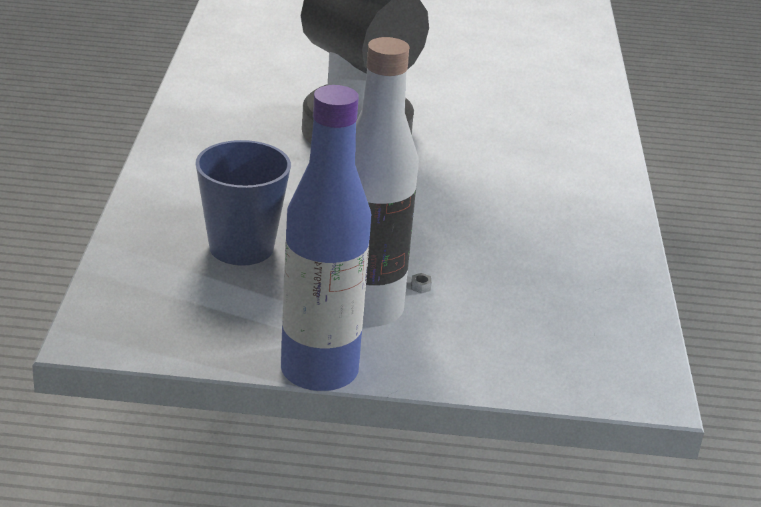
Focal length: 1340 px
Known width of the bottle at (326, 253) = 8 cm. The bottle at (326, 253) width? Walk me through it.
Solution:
Actual span = 8.0 cm (from the question)
There's nothing to calculate: the width is 8.0 cm.
